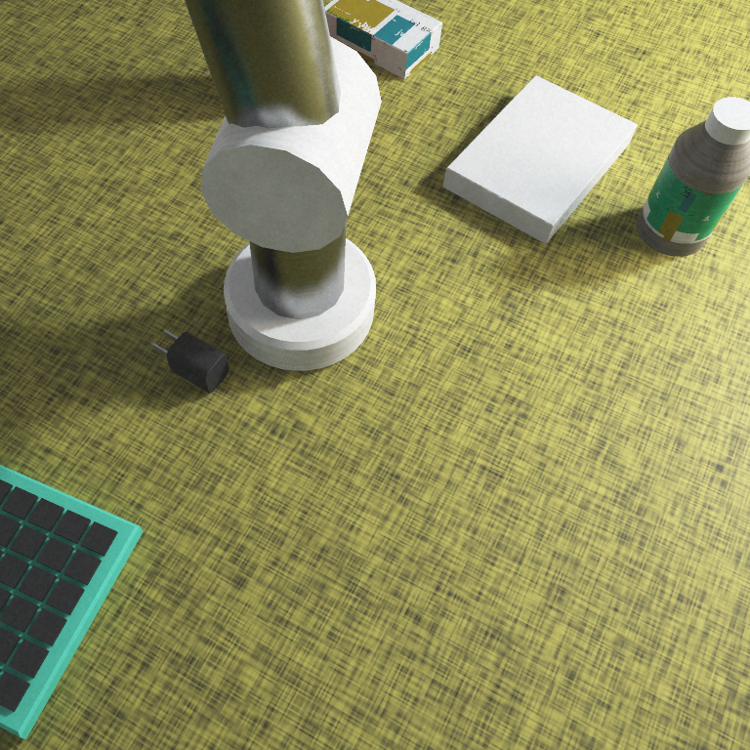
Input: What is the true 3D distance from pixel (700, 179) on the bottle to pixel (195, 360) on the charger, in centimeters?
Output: Around 35.9 centimeters.
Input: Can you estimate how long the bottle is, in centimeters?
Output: I'd put the bottle at 12 centimeters.
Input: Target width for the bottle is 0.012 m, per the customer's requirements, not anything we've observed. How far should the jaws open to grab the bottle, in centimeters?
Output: The bottle: about 5.2 centimeters.
